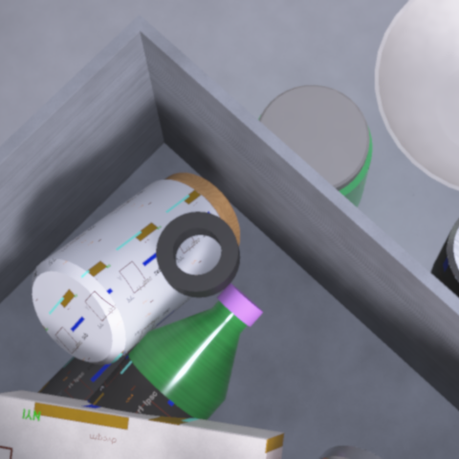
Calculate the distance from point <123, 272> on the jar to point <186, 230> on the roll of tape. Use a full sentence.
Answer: Going straight from point <123, 272> on the jar to point <186, 230> on the roll of tape covers 5 cm.
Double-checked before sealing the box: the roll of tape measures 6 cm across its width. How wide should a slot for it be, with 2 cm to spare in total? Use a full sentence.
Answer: That comes to 8 cm.
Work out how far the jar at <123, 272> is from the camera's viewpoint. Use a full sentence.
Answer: The depth of the jar at <123, 272> is 93 cm.
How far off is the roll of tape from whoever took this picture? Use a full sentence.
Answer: The distance from the camera to the roll of tape is 94 cm.
